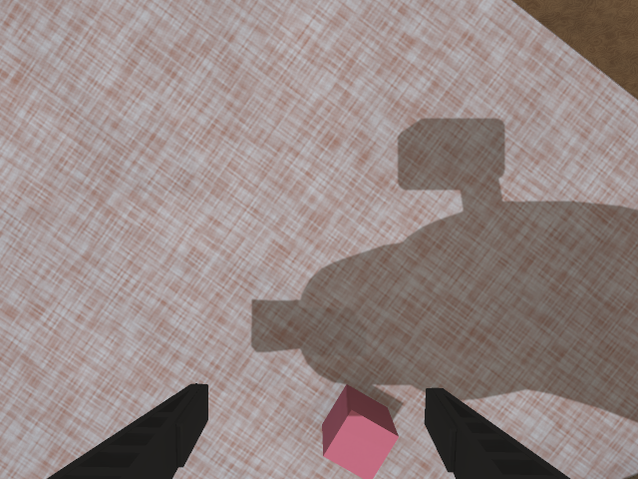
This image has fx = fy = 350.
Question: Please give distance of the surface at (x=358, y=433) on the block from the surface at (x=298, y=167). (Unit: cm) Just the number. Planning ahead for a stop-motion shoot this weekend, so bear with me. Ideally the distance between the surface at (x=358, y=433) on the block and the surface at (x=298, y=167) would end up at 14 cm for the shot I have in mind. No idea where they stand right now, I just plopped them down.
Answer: 10.5

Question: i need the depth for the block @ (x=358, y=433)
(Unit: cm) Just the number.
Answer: 13.1

